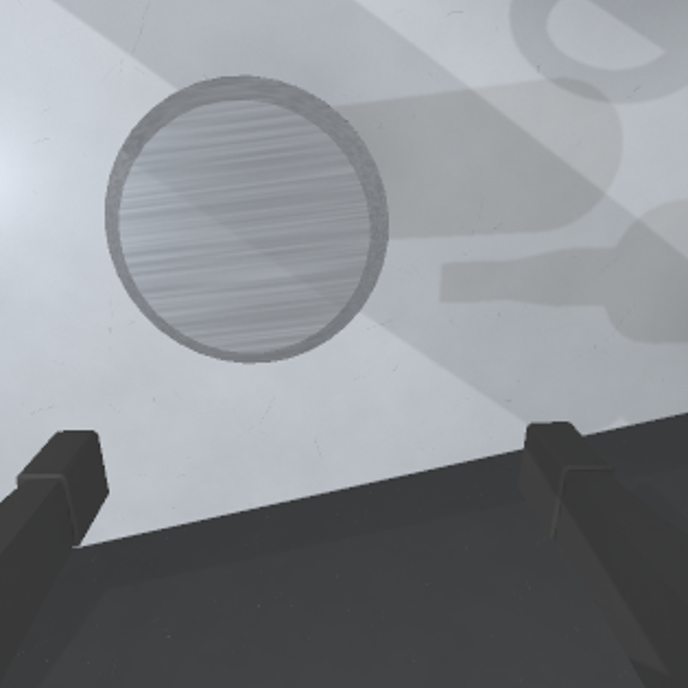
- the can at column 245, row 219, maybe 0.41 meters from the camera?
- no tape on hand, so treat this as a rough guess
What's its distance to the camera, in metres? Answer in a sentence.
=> The camera is separated from the can at column 245, row 219 by 0.089 meters.
